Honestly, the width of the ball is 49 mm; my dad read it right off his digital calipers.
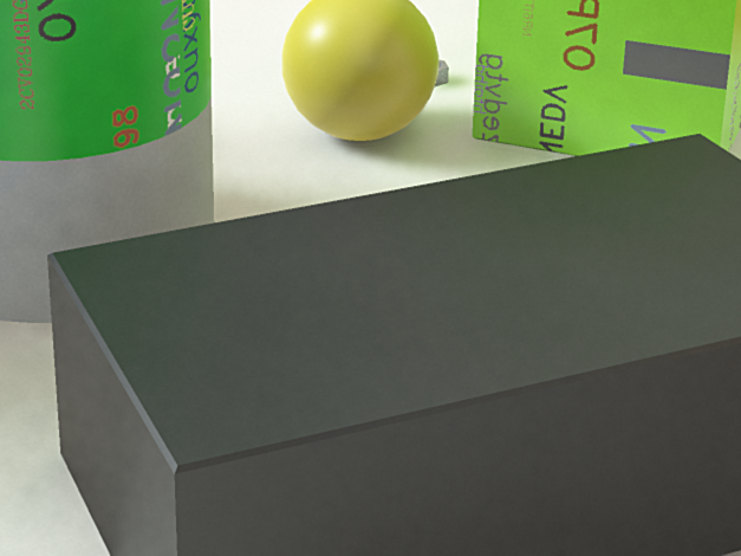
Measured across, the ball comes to 49 mm.
